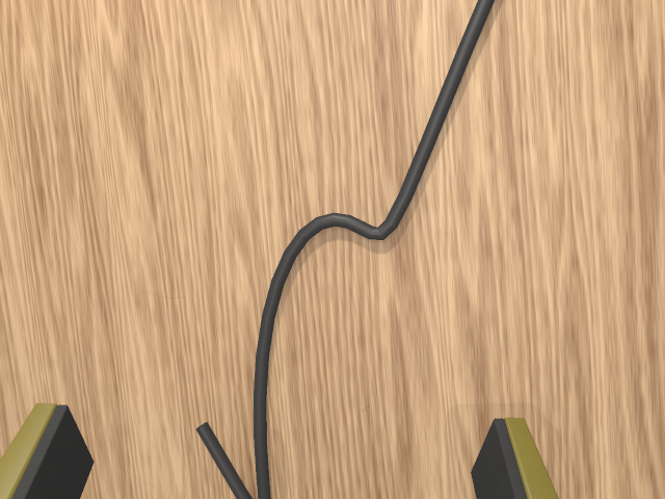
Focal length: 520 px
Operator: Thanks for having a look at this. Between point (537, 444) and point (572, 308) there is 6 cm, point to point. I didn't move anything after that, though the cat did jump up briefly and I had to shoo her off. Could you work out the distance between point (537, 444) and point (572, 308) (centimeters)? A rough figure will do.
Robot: 6
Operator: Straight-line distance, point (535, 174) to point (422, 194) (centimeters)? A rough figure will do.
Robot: 5
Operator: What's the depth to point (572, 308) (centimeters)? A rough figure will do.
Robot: 21
